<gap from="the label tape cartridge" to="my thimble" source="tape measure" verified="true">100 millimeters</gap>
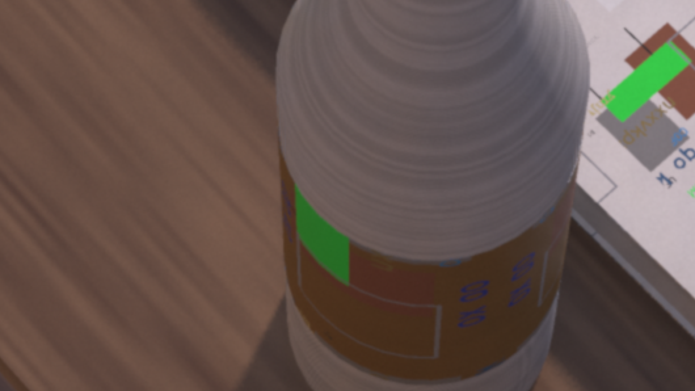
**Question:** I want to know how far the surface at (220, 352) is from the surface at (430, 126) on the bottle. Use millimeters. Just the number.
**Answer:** 168

